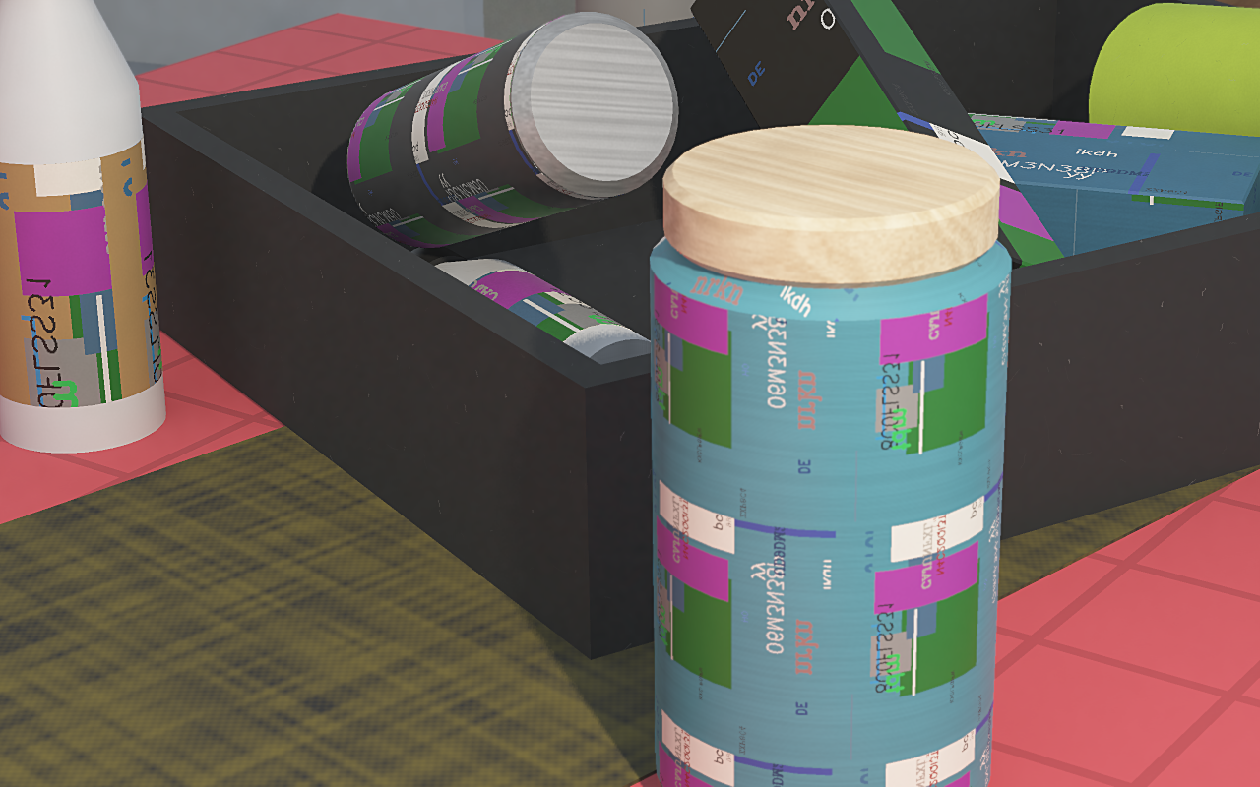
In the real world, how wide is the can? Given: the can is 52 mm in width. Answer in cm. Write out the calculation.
Real span = 5.2 cm (given)
No estimate is needed, so the answer is 5.2 cm.
